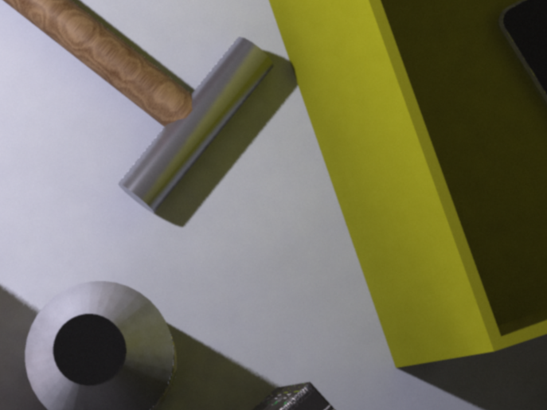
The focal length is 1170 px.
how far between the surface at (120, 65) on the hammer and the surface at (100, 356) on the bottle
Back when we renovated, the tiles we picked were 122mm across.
~231mm
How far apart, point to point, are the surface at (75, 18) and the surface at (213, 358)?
~210mm
